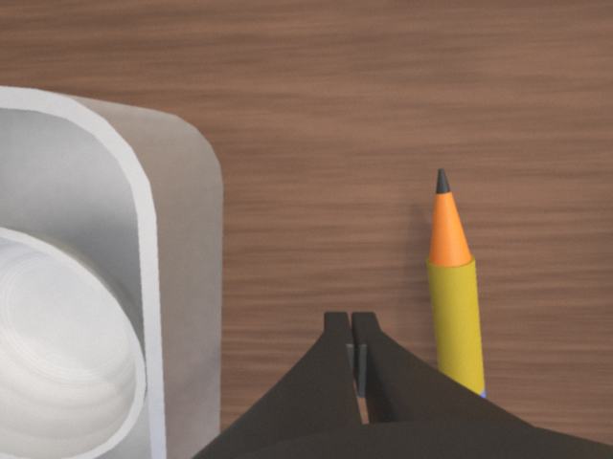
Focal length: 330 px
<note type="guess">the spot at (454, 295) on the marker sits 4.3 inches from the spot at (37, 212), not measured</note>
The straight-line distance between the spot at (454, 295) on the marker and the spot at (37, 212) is 5.7 inches.
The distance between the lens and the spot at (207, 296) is 4.2 inches.
